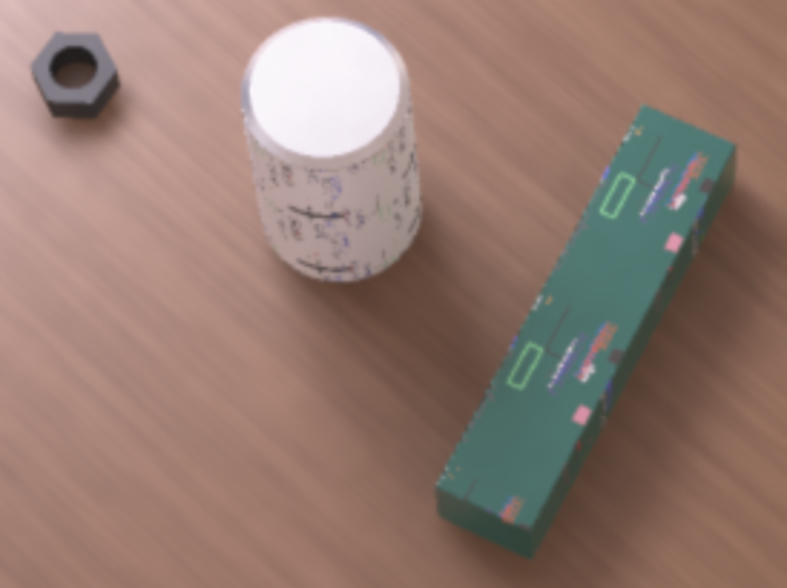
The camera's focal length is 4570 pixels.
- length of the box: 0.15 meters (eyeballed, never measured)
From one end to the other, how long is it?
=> 0.19 meters.
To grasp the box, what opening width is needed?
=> 0.05 meters.
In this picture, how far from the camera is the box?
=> 1.82 meters.
